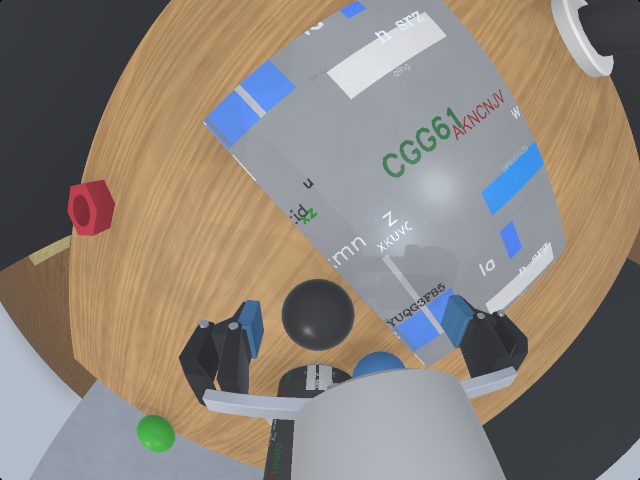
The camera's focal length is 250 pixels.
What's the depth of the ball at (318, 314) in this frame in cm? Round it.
Maybe 12 centimeters.

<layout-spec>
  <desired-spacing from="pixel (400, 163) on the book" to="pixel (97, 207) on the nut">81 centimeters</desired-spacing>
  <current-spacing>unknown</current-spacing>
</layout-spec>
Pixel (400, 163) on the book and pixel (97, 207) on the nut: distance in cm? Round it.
20 centimeters

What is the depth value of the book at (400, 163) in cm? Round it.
I'd estimate 12 centimeters.

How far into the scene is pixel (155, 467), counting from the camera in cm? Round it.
Somewhere near 28 centimeters.

